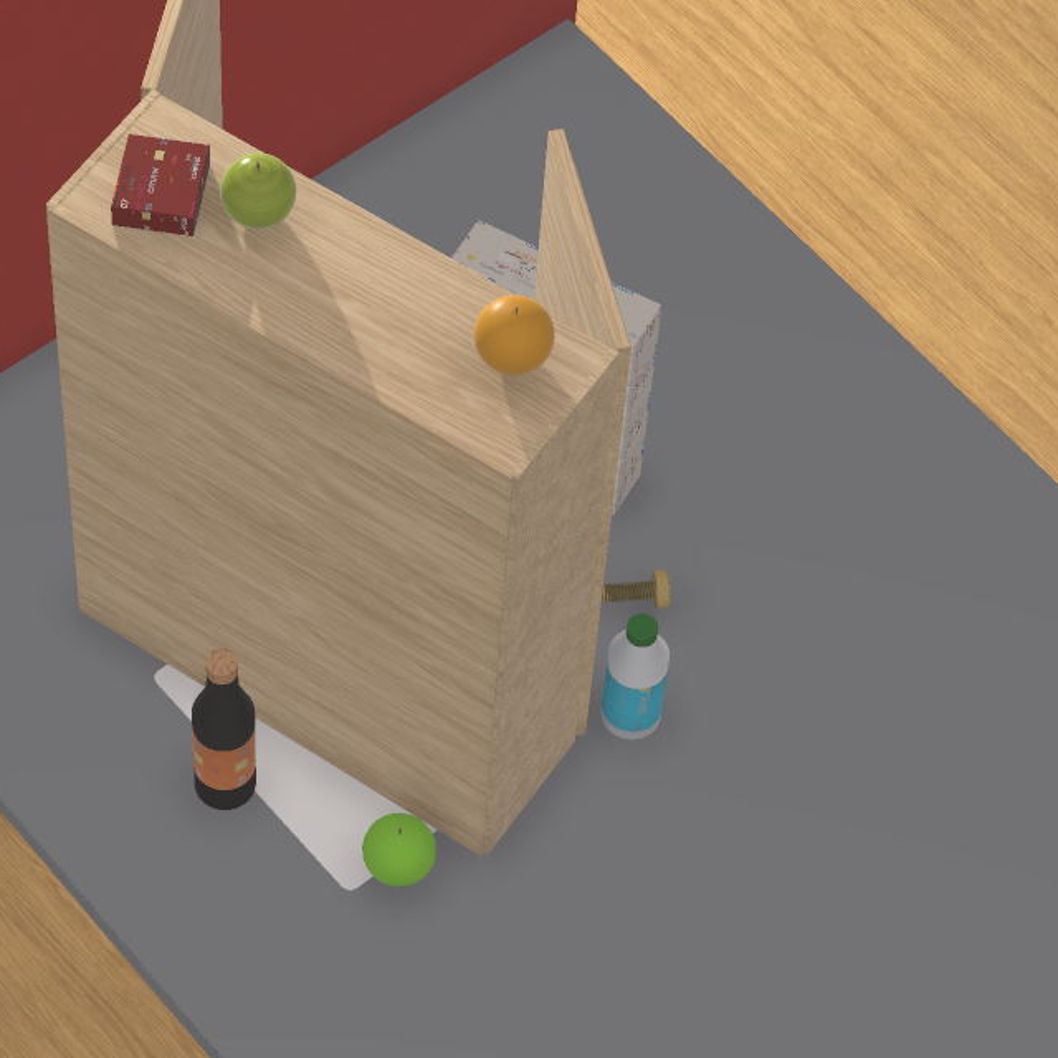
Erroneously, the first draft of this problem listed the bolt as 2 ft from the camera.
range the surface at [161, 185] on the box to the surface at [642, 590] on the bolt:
3 ft.
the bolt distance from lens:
14 ft.
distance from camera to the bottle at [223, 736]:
13 ft.
